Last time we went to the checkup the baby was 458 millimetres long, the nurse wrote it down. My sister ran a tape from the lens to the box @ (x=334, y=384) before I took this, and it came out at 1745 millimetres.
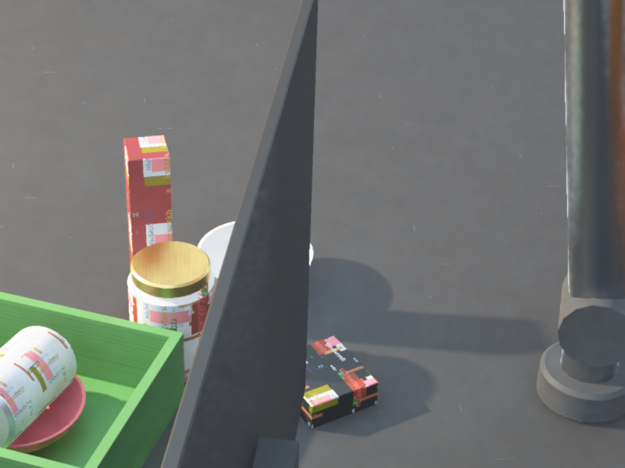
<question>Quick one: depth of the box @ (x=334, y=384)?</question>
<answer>1745 millimetres</answer>
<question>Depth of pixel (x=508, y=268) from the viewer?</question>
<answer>2021 millimetres</answer>
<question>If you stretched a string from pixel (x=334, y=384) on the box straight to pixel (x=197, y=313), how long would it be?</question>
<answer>189 millimetres</answer>
